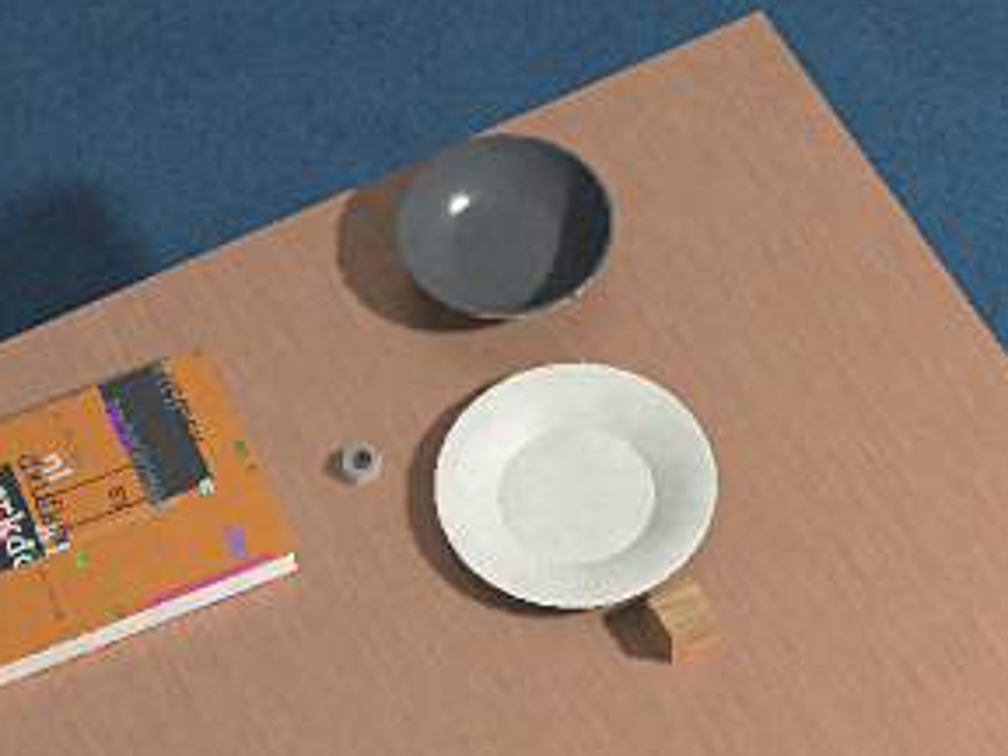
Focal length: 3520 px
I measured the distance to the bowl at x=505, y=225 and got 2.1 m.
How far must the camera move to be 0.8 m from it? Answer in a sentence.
Going by the figure you gave, it's 1.3 m.
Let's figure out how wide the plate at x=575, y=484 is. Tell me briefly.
0.16 m
